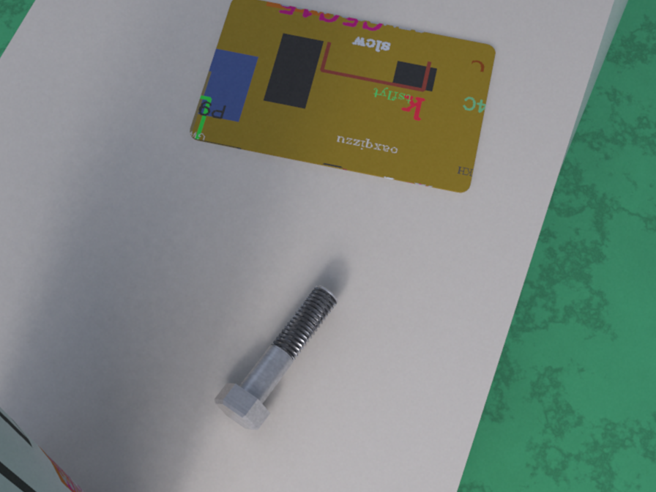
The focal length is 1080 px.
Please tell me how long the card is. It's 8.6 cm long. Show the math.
True size = 8.6 cm (your figure)
Answer: 8.6 cm
